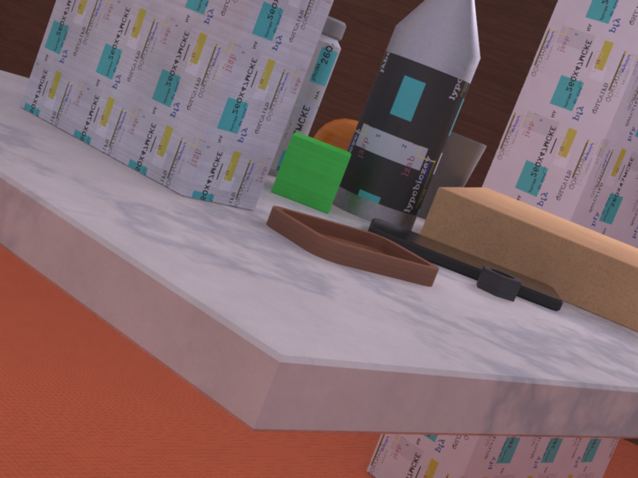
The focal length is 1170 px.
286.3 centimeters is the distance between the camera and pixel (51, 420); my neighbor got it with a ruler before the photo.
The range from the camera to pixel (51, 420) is 286.3 centimeters.
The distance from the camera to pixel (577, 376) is 81.5 centimeters.
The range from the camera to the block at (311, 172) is 115.5 centimeters.
